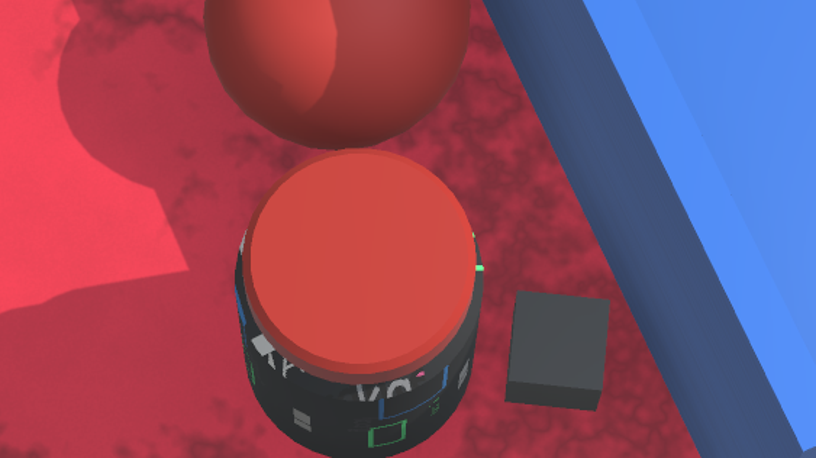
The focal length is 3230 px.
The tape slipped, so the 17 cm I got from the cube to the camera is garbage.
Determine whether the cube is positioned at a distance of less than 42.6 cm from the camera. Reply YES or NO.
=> NO
